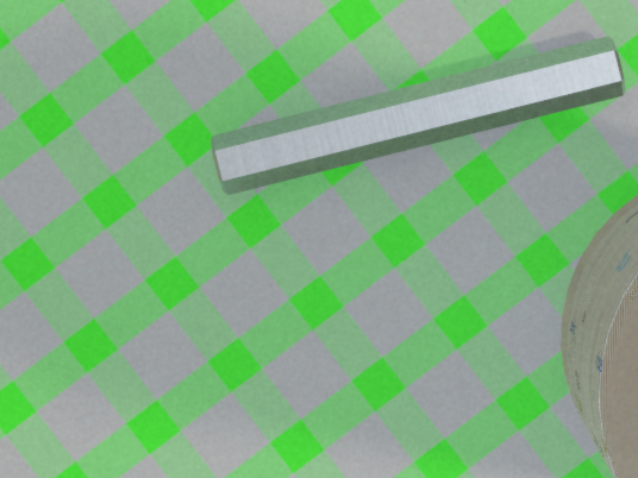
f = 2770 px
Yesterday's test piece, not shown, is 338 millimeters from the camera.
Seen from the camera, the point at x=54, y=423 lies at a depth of 414 millimeters.
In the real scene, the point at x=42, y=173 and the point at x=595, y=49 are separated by 84 millimeters, point to point.
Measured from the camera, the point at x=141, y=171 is 412 millimeters away.
